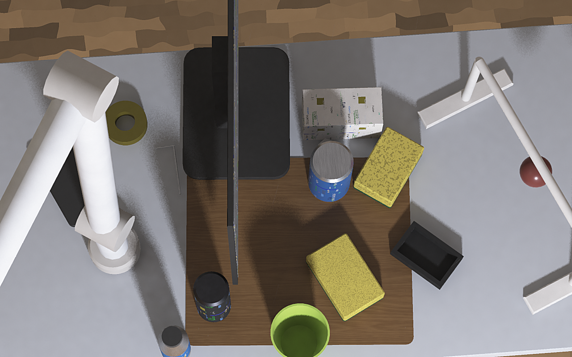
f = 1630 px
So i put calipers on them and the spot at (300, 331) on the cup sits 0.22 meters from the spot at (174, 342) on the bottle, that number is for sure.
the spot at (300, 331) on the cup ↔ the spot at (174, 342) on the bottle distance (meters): 0.22
